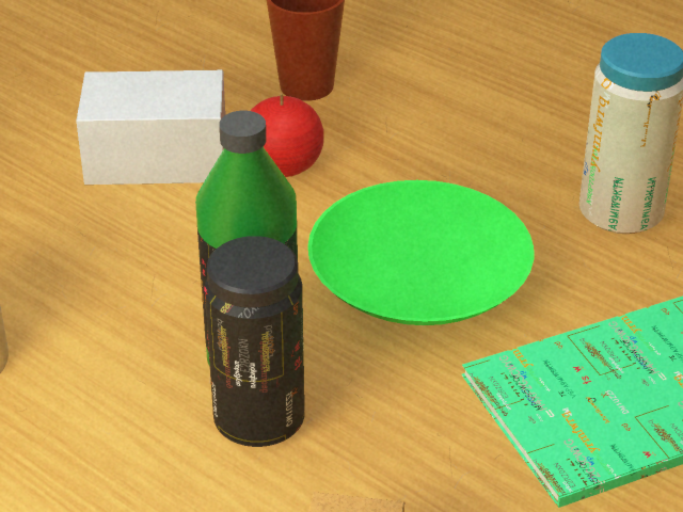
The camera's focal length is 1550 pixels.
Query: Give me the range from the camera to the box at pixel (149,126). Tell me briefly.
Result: It's roughly 49.1 inches from the lens.
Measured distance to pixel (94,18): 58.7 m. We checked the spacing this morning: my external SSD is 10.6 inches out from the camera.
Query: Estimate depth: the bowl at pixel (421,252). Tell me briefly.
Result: Depth: 47.6 inches.
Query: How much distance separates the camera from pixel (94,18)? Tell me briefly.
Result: That 58.7 m doesn't fit this picture. I'd estimate 58.7 inches.
